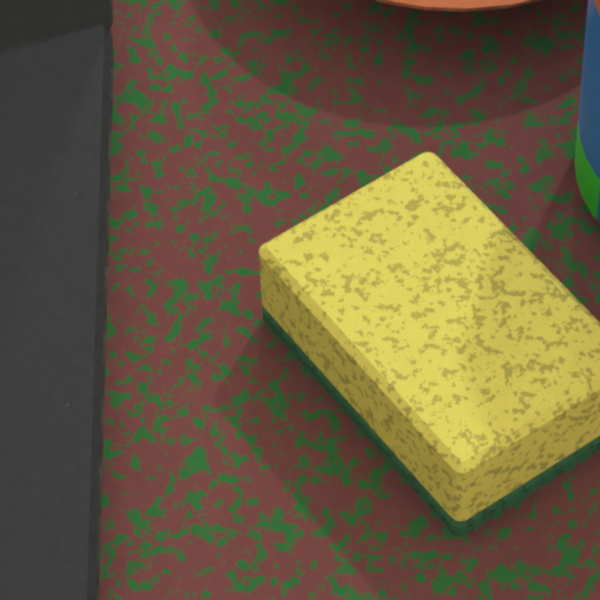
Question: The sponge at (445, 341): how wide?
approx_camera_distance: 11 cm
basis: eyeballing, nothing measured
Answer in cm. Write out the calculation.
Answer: Distance ≈ 72.7 cm
Endpoints: (351, 420), (536, 257)
Span in the image = √((536 − 351)² + (420 − 257)²) = 247 px
Focal length ≈ 2800 px
True span = distance × span in the image / focal length = 72.7 × 247 / 2800 = 6.4 cm
